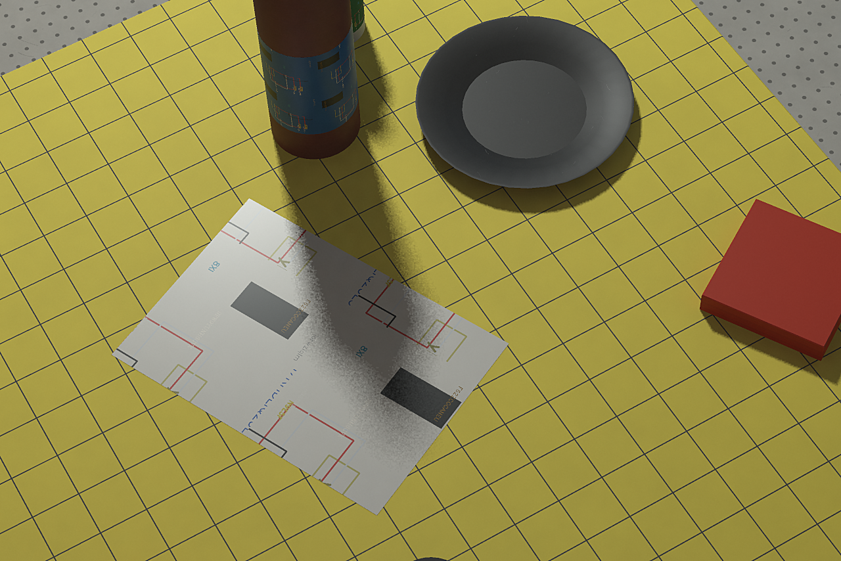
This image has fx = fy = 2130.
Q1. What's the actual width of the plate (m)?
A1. 0.21 meters

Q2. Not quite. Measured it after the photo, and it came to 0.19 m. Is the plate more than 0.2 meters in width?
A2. Nope

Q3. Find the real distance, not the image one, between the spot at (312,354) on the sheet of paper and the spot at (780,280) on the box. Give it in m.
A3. 0.39 meters

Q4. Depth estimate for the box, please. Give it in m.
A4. 1.74 meters

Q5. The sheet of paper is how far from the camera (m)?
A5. 1.74 meters

